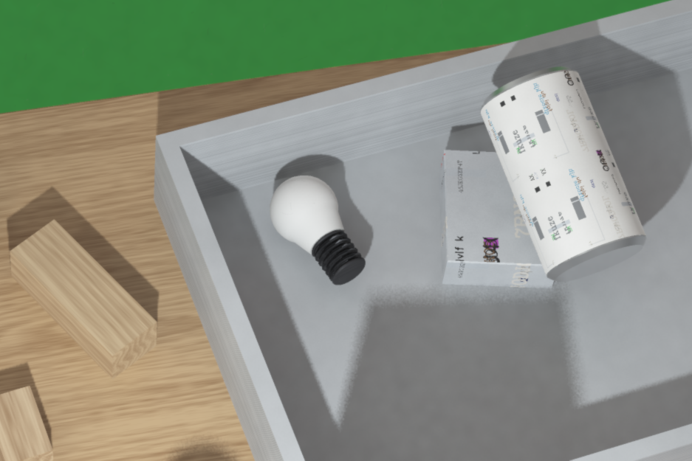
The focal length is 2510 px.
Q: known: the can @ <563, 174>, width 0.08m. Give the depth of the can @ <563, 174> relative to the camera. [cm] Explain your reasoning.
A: Real size = 8.0 cm (as stated)
Edge pixels: (513, 193), (611, 153)
Size in pixels = √((611 − 513)² + (193 − 153)²) = 106 px
Distance = focal length × real size / size in pixels = 2510 × 8.0 / 106 = 189.4 cm
